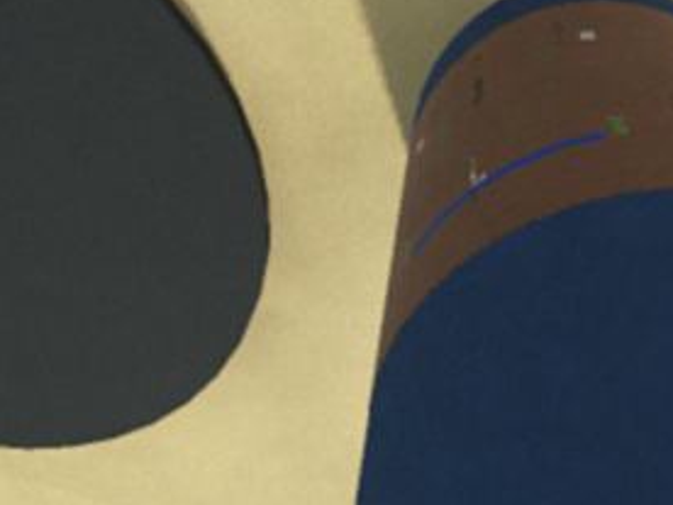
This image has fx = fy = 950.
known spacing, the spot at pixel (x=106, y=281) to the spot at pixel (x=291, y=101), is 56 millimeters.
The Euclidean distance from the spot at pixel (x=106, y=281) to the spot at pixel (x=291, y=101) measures 56 millimeters.
